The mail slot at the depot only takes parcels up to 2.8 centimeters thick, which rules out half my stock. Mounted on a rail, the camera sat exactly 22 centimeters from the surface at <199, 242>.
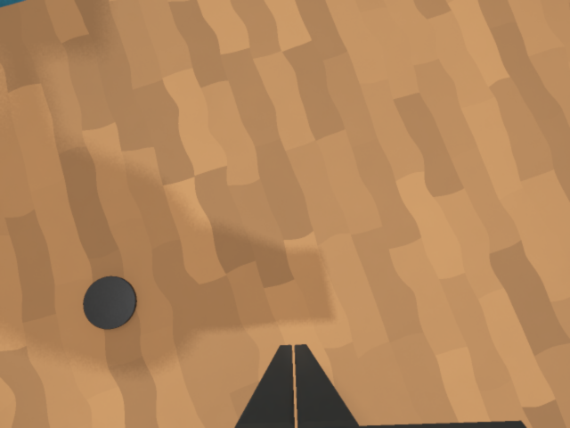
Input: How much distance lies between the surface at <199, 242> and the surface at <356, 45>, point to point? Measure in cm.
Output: 14.1 centimetres.
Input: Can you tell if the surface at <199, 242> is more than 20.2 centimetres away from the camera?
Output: Yes.
